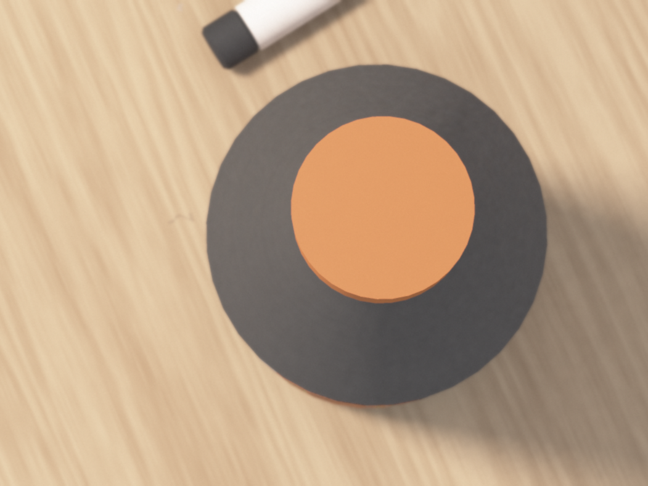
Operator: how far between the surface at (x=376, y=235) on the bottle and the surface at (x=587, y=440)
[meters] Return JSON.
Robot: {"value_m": 0.18}
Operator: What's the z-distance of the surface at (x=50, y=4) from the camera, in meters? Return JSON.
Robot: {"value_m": 0.543}
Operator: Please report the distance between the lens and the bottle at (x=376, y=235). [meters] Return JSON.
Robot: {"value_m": 0.37}
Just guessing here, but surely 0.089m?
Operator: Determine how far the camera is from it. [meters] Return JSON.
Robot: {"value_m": 0.37}
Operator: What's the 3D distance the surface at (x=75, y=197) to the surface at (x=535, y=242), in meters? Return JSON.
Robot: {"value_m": 0.158}
